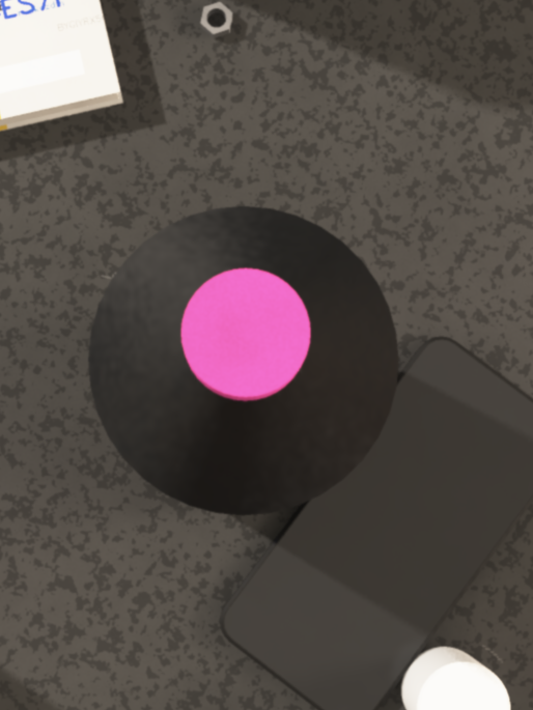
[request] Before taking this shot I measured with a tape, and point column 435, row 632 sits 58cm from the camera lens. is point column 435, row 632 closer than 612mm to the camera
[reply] yes
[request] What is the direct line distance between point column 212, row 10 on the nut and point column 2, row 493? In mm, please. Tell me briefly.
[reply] Straight line: 203mm.
